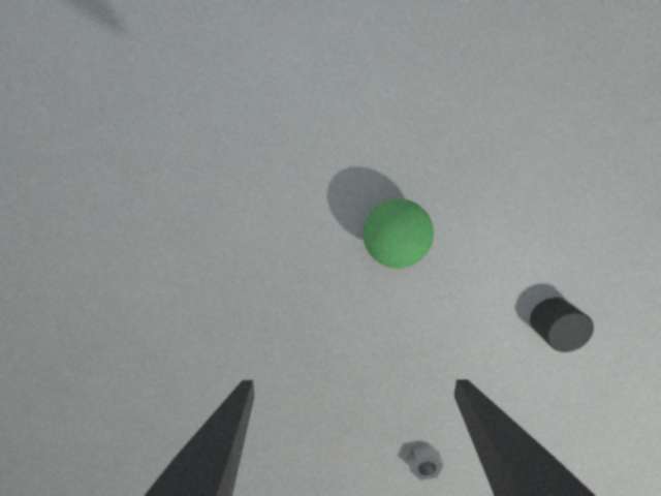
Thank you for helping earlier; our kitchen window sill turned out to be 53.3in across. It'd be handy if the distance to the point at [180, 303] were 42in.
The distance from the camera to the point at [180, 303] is 13.3in.
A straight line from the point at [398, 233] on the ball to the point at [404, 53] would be 5.5in long.
